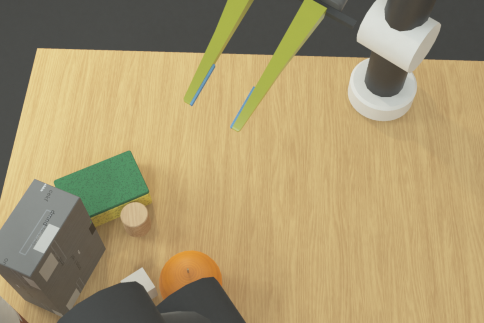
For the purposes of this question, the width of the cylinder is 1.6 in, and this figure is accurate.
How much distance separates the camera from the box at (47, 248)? ~32.8 in
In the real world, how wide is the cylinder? 1.6 in
